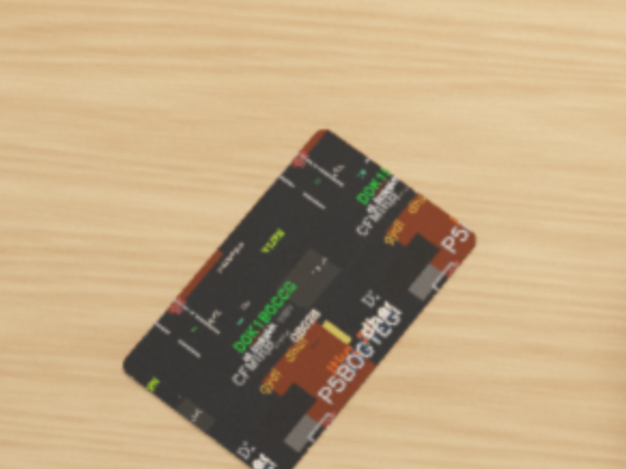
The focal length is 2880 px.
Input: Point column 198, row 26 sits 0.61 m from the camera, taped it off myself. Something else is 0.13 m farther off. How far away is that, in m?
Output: 0.74 m
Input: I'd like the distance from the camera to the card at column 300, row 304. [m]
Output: 0.585 m
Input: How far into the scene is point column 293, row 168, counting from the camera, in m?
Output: 0.596 m
